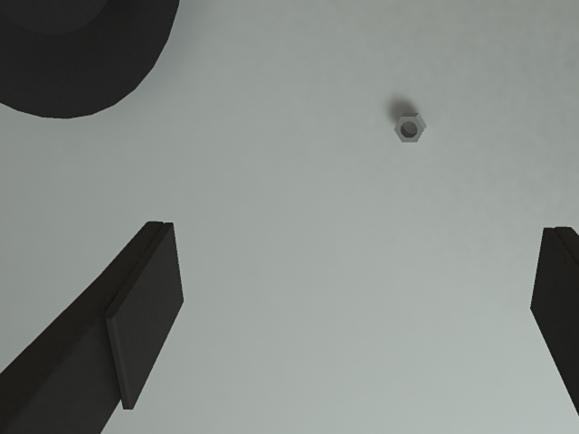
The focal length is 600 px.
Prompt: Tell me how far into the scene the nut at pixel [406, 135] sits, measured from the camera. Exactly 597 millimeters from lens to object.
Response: 597 millimeters

